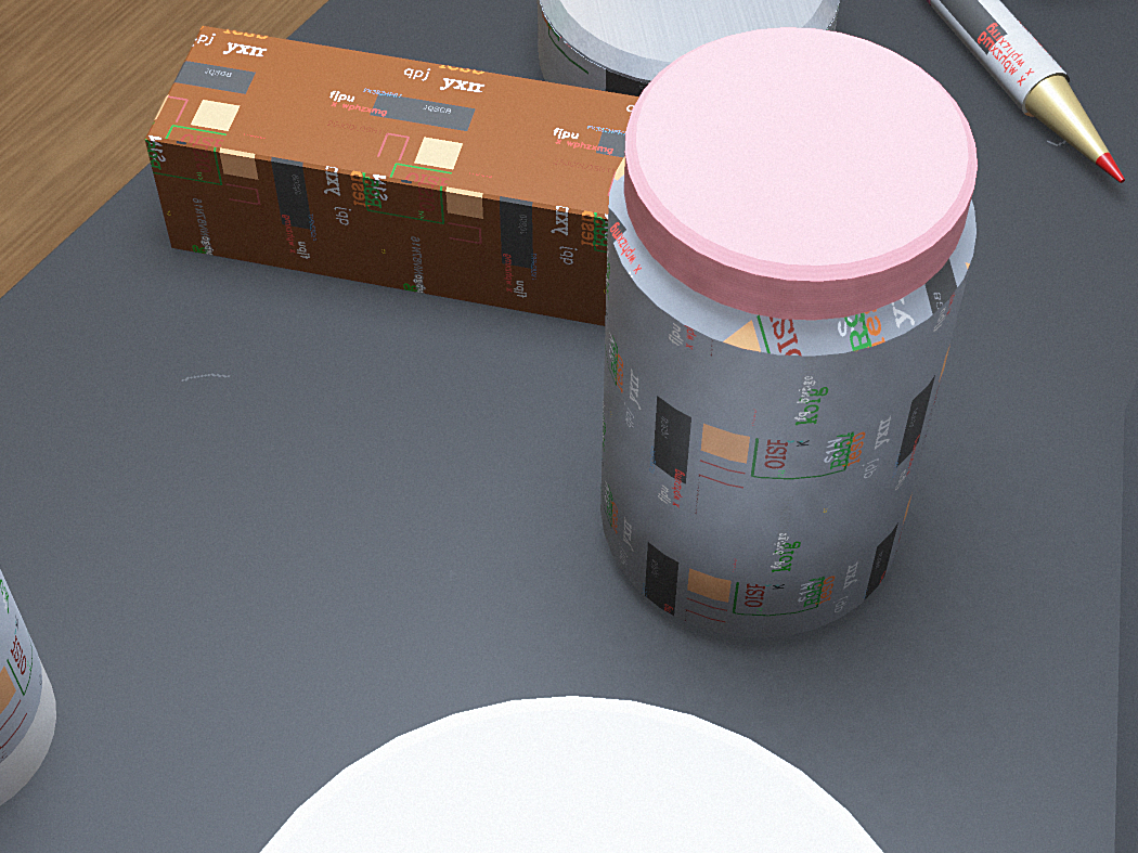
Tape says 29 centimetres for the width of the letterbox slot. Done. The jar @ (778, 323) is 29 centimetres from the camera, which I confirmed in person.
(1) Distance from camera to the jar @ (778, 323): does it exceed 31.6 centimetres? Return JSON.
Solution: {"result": false}
